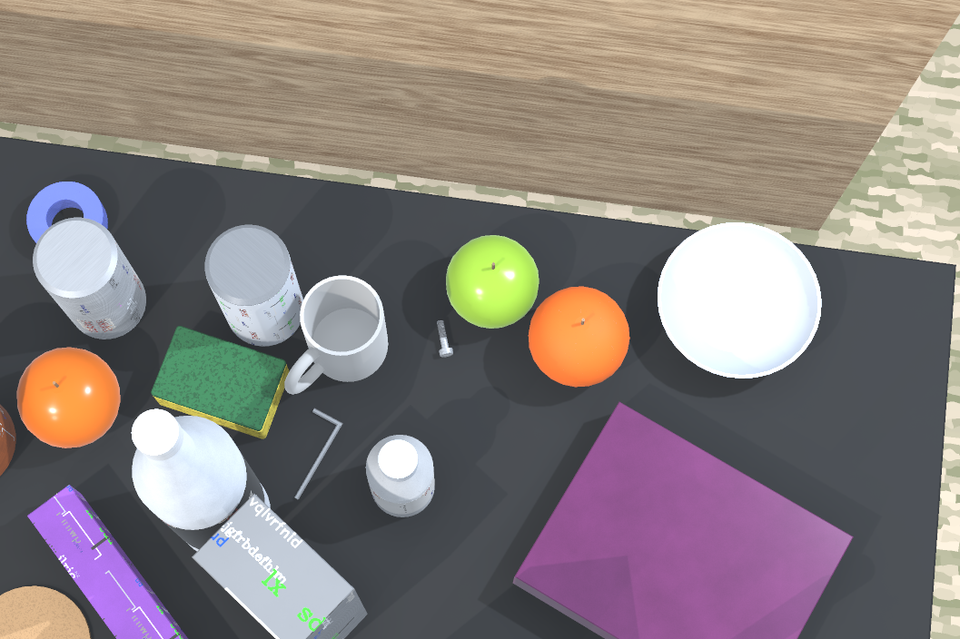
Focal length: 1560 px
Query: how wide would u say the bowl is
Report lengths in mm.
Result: 133 millimetres.
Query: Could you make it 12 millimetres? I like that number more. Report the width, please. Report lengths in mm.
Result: 133 millimetres.
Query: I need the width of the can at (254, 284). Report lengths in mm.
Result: 63 millimetres.
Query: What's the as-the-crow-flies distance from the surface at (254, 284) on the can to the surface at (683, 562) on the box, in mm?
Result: 397 millimetres.
